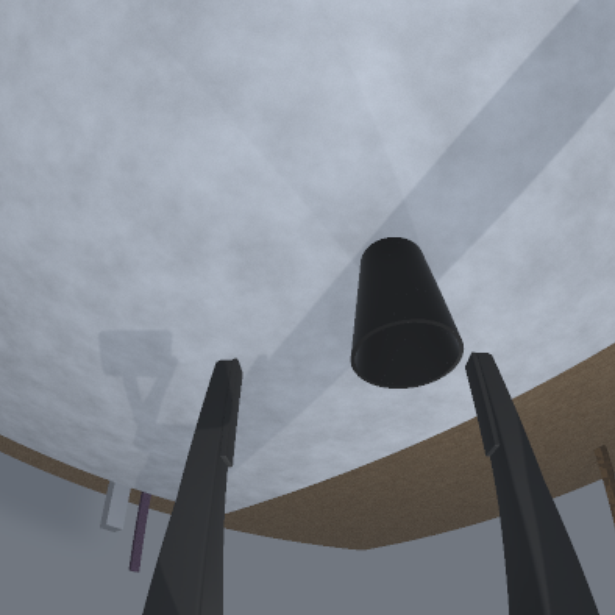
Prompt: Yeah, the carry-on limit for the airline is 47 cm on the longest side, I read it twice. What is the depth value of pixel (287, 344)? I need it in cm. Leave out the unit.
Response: 39.9

